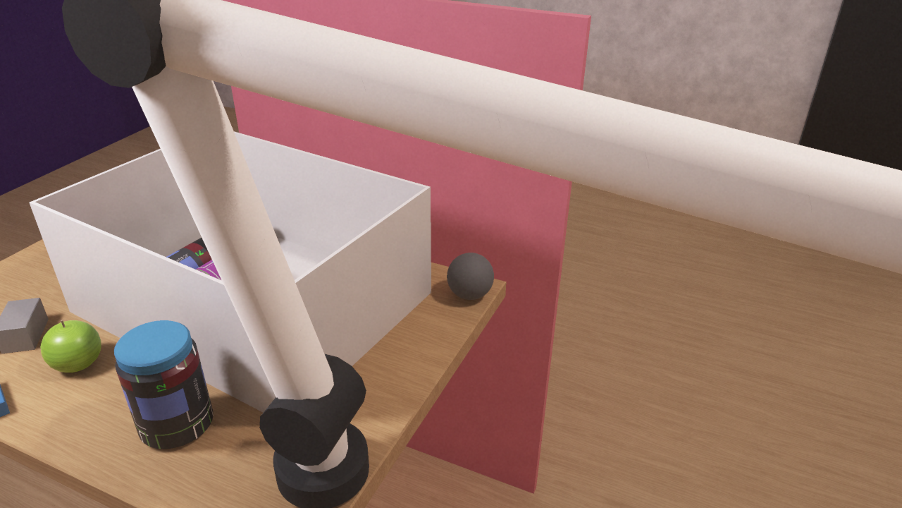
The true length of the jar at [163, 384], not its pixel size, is 13 cm.
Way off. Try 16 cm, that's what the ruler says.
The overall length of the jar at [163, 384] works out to 16 cm.
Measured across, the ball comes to 8 cm.
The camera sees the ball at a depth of 108 cm.
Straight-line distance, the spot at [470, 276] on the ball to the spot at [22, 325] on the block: 68 cm.
